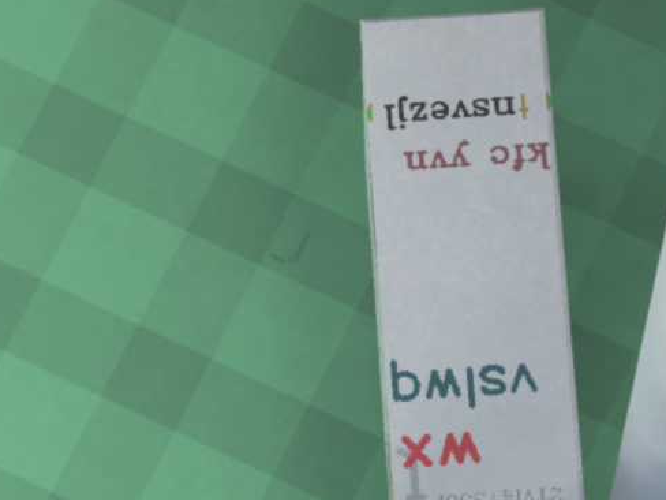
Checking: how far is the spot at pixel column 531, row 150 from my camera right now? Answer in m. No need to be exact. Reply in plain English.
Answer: It's about 0.63 meters away.
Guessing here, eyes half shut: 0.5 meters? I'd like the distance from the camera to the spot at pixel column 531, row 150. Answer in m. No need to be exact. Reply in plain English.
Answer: Around 0.63 meters.
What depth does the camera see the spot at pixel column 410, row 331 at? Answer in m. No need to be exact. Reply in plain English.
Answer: The depth is 0.62 meters.
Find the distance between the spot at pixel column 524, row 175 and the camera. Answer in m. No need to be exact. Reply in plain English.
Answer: It's 0.63 meters away.
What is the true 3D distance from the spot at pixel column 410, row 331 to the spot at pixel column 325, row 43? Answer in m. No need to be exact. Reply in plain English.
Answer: Looks like 0.1 meters.
